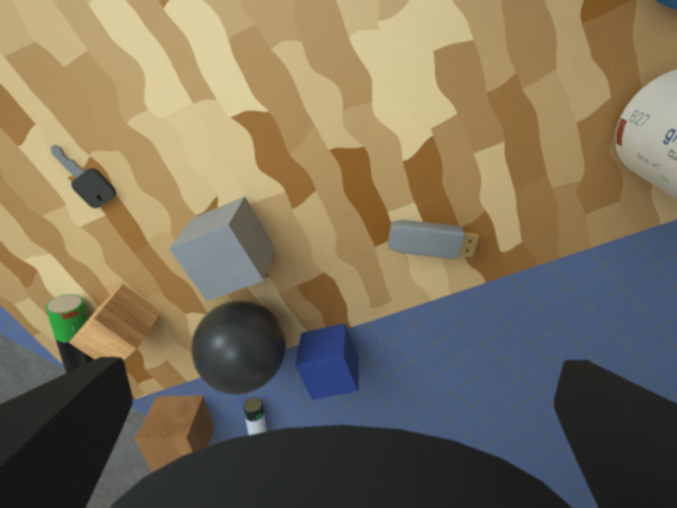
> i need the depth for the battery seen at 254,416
32.3 cm.
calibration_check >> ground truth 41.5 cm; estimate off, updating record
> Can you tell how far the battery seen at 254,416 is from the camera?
41.5 cm.
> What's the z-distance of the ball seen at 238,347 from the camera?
30.9 cm.
